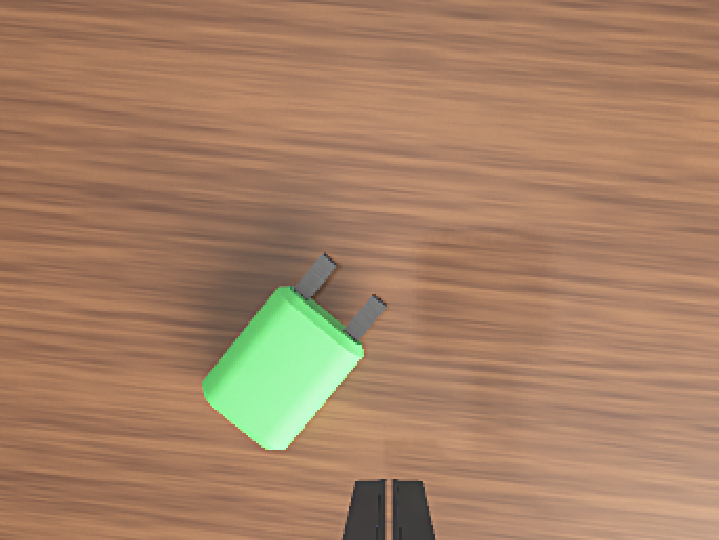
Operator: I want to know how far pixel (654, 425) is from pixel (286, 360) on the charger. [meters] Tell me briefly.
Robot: Straight-line distance, pixel (286, 360) on the charger to pixel (654, 425): 0.132m.
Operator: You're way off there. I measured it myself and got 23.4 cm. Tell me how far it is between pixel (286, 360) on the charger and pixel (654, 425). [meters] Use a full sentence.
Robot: Between pixel (286, 360) on the charger and pixel (654, 425), the distance is 0.234m.
